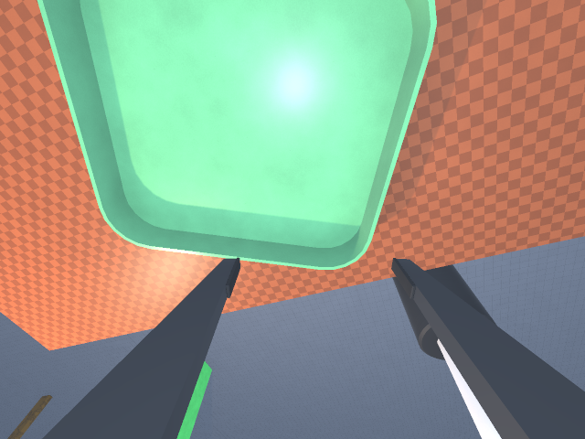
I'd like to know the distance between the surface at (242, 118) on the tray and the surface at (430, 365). Around 185.2cm.
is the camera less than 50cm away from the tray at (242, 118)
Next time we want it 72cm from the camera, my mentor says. Yes.
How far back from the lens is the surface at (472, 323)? I'd estimate 7.9cm.
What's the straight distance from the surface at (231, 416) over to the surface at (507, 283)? roughly 207.8cm
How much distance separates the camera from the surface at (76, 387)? 193.4cm.
